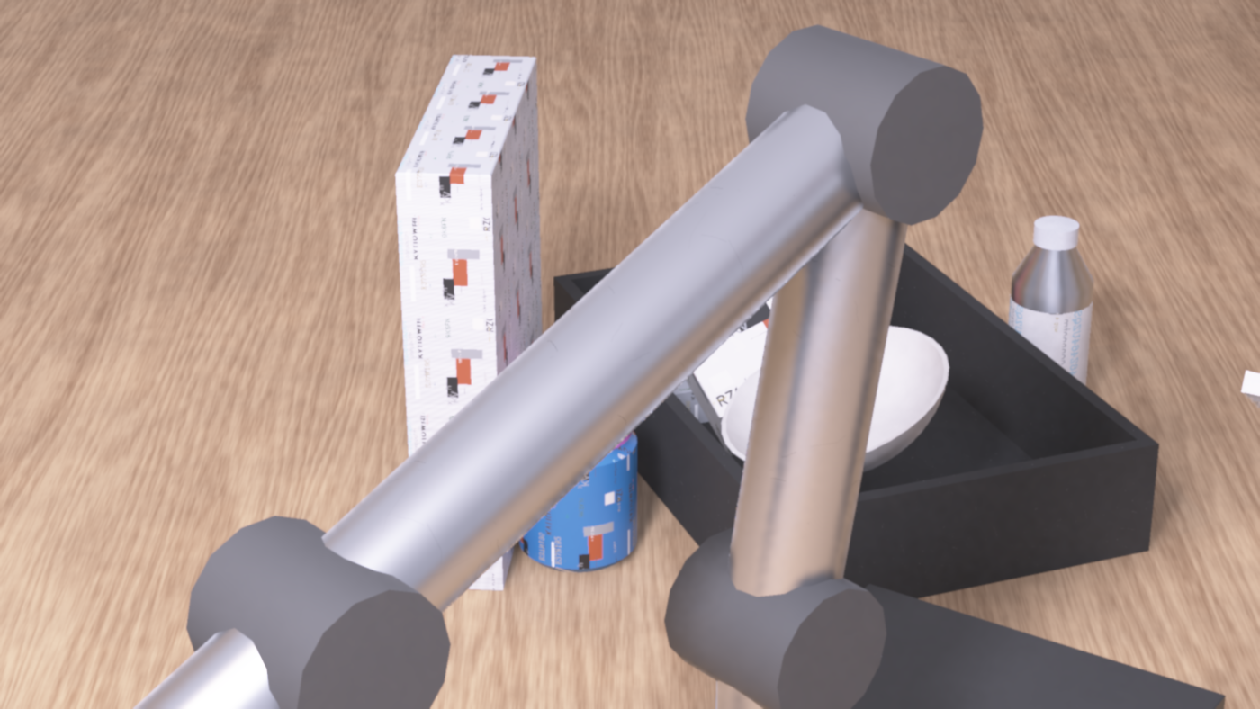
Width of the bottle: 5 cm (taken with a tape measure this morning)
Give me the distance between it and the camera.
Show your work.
True span ≈ 5.0 cm (as stated)
Opposite edges: (1011, 295), (1091, 302)
Apparent span = √((1091 - 1011)² + (302 - 295)²) = 80 px
Focal length ≈ 2480 px
Depth = focal length × true span / apparent span = 2480 × 5.0 / 80 = 155.0 cm
